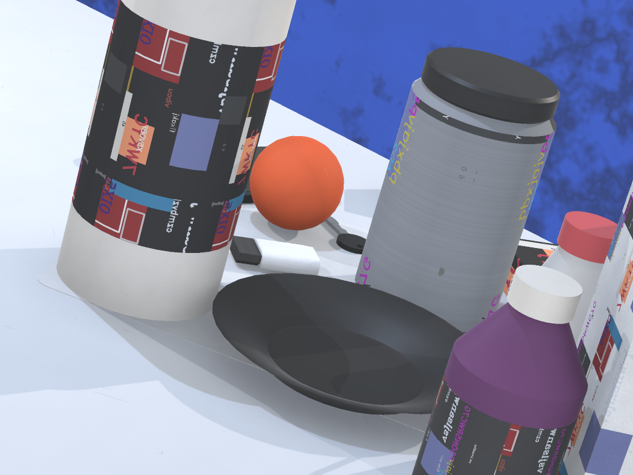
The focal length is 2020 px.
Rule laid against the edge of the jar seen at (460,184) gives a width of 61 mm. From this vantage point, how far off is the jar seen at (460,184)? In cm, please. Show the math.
Physical span ≈ 6.1 cm (as stated)
Edge pixels: (388, 164), (529, 210)
Apparent span = √((529 - 388)² + (210 - 164)²) = 148 px
Distance from the camera = focal length · physical span / apparent span = 2020 · 6.1 / 148 = 83.3 cm
